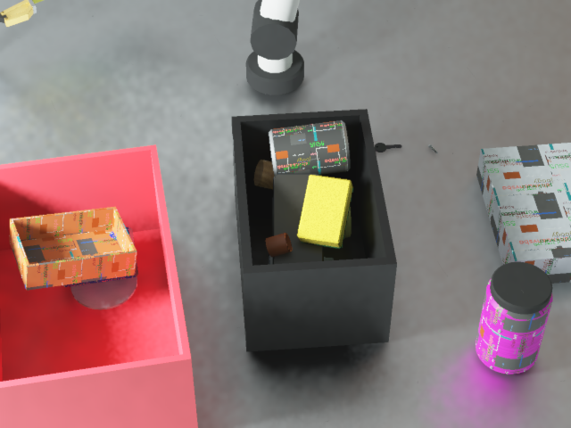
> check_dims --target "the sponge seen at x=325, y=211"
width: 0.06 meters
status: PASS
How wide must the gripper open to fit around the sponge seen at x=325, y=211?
0.06 meters wide.

